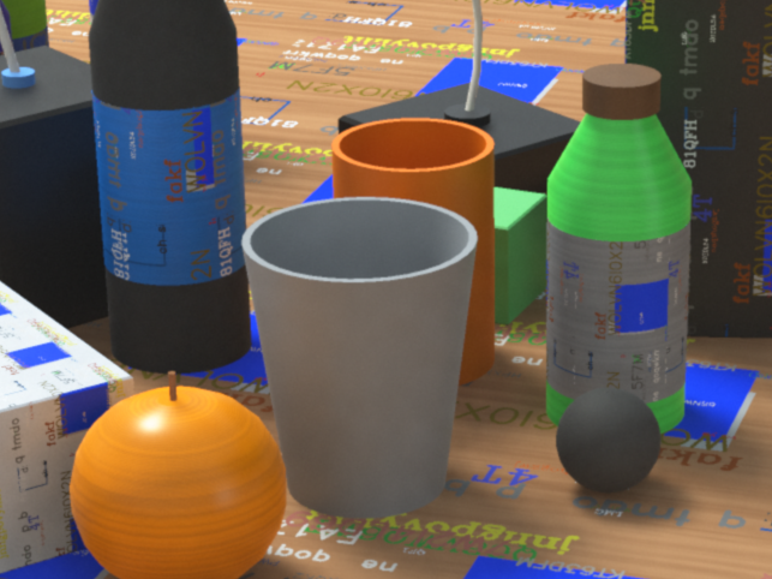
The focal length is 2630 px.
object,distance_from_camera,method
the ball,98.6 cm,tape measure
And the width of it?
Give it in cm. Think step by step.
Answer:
Depth ~ 98.6 cm (as stated)
Edge pixels: (556, 440), (659, 440)
Size in the image = 659 - 556 = 103 px
True size = depth * size in the image / focal length = 98.6 * 103 / 2630 = 3.9 cm
